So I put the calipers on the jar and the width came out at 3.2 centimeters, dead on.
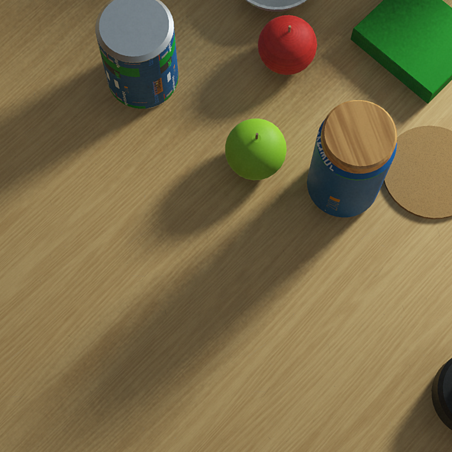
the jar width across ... 3.2 centimeters
